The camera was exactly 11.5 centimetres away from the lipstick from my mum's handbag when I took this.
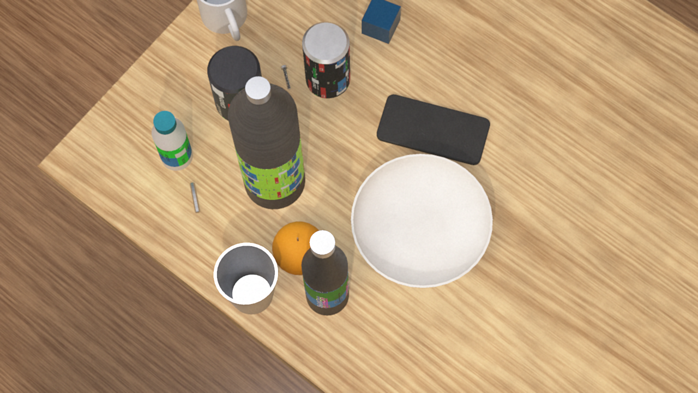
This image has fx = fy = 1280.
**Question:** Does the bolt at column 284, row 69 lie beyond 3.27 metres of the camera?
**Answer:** No.

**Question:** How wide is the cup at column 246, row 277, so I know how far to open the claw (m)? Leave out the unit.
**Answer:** 0.09

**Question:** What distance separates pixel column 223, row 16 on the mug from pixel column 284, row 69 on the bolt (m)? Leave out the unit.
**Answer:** 0.12

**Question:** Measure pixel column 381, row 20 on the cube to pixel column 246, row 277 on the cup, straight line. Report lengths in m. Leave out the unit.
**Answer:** 0.43

